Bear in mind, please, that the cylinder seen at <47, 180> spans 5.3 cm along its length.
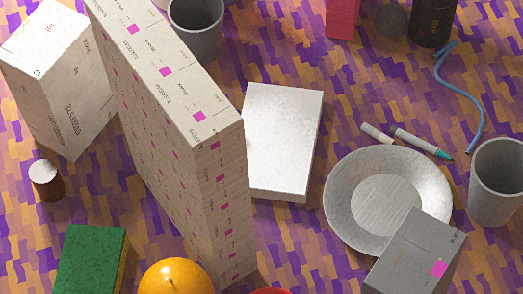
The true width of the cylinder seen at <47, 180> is 3.3 cm.
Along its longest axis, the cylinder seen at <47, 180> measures 5.3 cm.
